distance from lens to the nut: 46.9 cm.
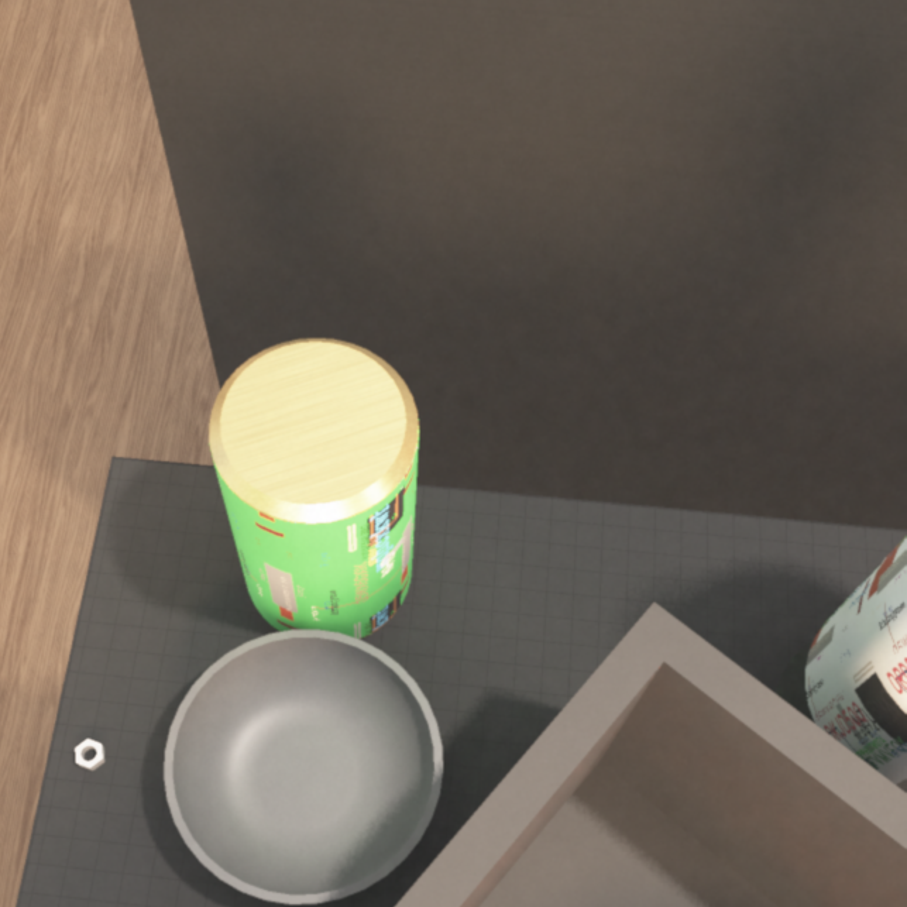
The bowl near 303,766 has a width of 9.7 cm.
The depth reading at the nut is 46.9 cm.
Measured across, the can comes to 6.4 cm.
